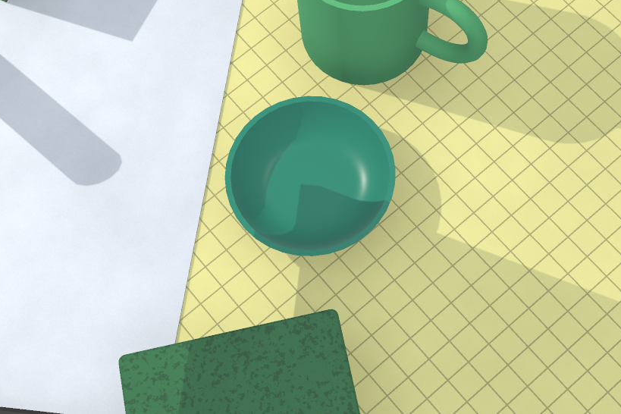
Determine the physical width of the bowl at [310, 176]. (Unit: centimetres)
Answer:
8.6cm.
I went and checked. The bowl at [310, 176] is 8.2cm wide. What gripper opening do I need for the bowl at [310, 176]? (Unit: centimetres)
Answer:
8.2cm.
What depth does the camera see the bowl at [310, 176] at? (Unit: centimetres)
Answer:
58.2cm.
